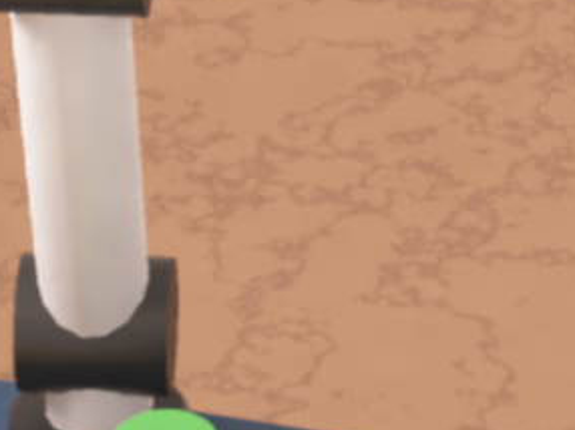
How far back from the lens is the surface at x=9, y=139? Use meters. 4.06m.
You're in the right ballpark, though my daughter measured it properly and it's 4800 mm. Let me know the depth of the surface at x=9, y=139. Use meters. 4.8m.
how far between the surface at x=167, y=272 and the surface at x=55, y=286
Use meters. 0.09m.
